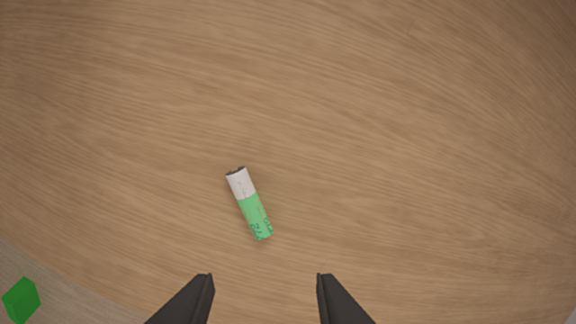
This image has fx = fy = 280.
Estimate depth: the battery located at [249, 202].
23 cm.
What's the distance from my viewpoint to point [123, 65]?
21 cm.
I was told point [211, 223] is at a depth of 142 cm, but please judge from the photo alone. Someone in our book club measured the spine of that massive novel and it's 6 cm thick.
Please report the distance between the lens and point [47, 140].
22 cm.
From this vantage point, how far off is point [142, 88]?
22 cm.
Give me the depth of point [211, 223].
25 cm.
